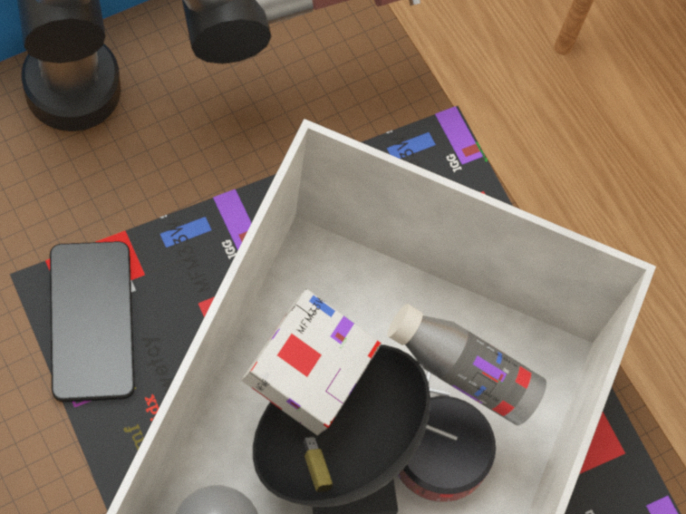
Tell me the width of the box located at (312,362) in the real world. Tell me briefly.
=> Close to 7.6 cm.
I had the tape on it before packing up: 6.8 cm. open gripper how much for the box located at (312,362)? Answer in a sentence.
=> It's 6.8 cm.
